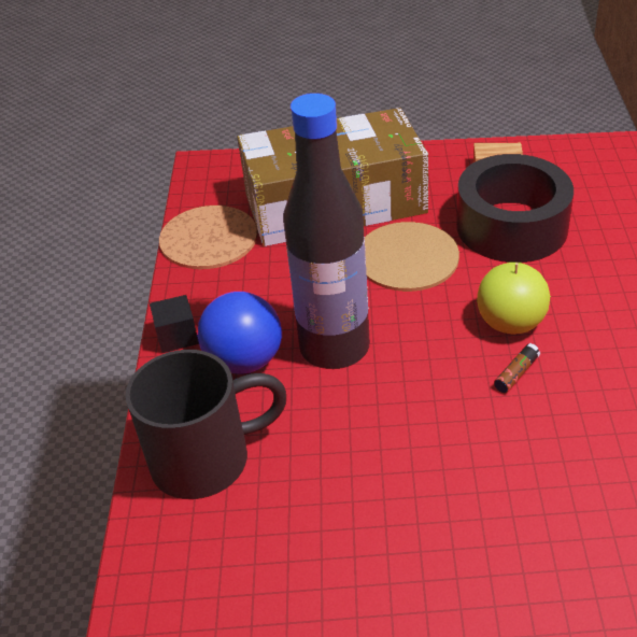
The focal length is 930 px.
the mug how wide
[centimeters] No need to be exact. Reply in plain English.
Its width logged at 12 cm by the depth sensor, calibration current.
Using the given value, 12 cm.
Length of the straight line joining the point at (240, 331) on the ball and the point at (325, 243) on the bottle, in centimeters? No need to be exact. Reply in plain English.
13 cm
